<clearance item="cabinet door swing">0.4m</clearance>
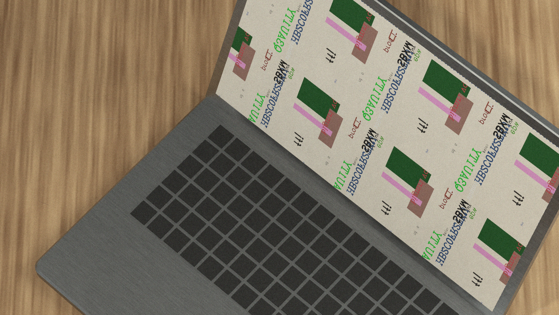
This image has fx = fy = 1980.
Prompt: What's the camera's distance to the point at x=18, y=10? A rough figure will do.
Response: 1.8m.

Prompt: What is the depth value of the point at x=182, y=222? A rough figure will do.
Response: 1.6m.

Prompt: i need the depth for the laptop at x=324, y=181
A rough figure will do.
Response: 1.7m.

